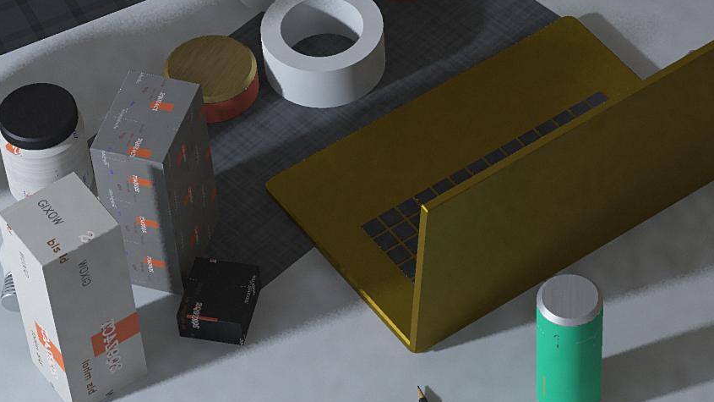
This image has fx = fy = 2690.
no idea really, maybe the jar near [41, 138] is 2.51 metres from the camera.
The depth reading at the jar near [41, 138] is 2.32 metres.
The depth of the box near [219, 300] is 2.28 metres.
